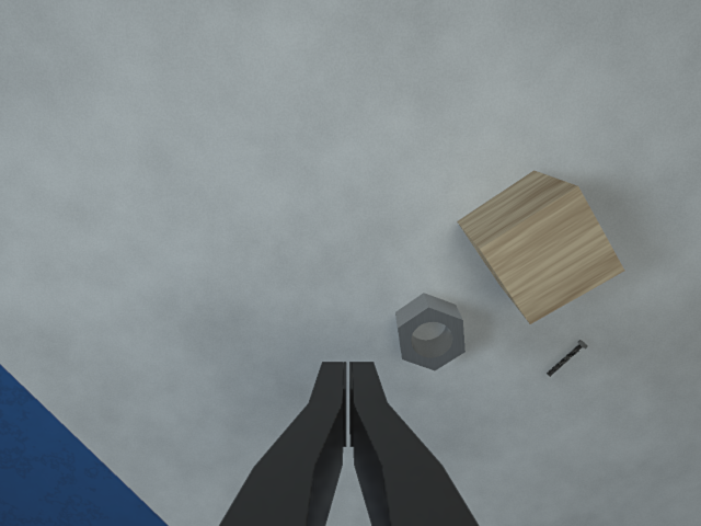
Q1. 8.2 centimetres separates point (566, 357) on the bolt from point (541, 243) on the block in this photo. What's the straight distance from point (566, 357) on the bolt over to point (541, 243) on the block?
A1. 8.2 centimetres

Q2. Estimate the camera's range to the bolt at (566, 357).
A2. 18.8 centimetres

